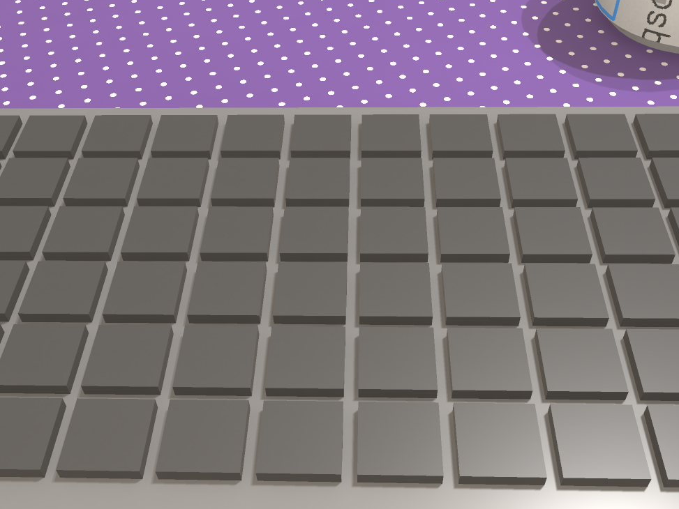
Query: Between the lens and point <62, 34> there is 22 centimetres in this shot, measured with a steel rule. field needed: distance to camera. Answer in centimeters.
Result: 22 centimetres.
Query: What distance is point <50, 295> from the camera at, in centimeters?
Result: Approximately 13.7 centimetres.
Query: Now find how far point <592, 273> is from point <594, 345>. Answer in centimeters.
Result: Approximately 1.6 centimetres.
